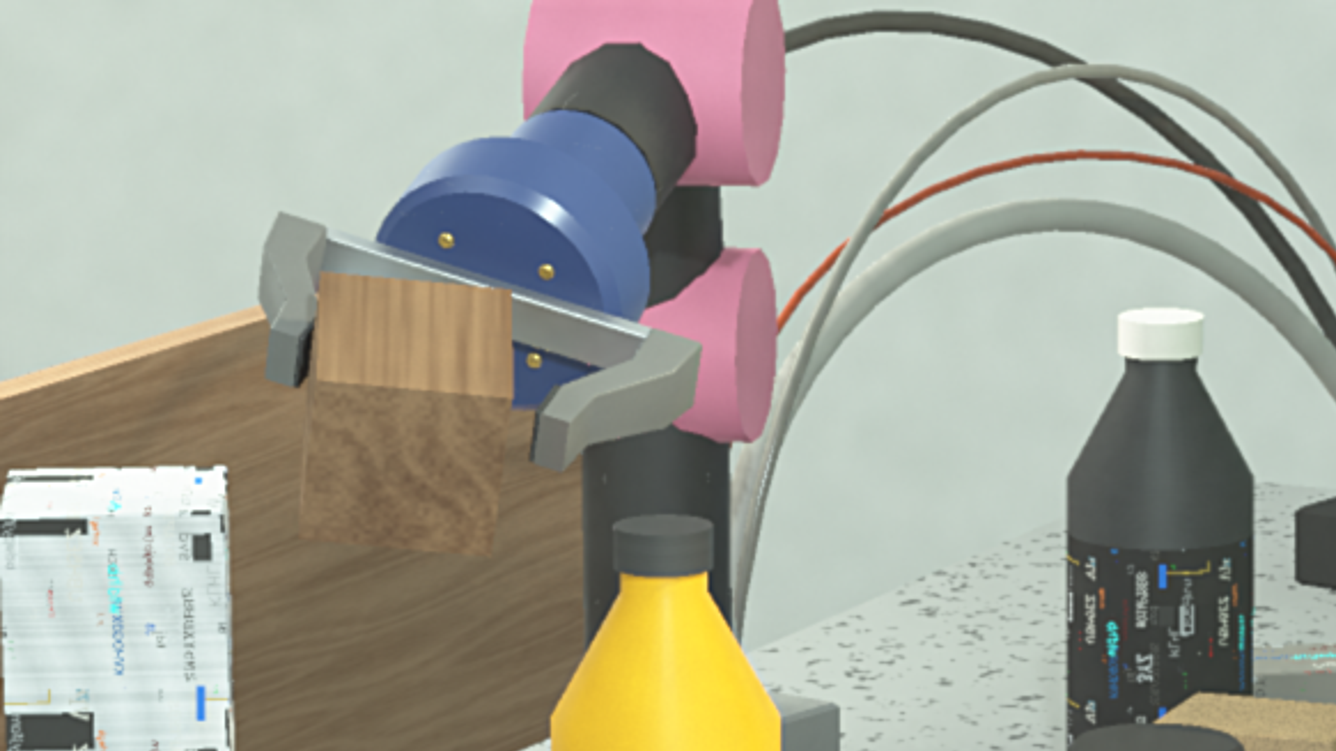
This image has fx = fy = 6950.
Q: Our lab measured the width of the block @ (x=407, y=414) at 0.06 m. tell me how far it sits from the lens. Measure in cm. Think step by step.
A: Real size ≈ 6.0 cm (your figure)
Edges: (307, 405), (508, 424)
Apparent size = √((508 − 307)² + (424 − 405)²) = 202 px
Depth = focal length × real size ÷ apparent size = 6950 × 6.0 ÷ 202 = 206.4 cm
